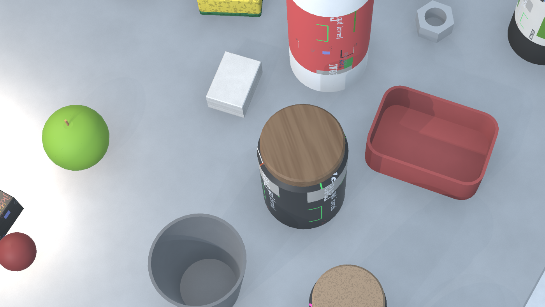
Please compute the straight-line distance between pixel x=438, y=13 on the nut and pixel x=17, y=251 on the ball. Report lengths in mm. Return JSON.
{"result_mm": 528}

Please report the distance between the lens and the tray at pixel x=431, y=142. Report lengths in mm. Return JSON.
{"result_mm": 948}

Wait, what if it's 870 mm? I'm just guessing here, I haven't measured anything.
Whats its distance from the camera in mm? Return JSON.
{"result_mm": 948}

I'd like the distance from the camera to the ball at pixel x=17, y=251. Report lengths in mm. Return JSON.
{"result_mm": 883}

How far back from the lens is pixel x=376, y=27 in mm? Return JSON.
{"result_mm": 1011}

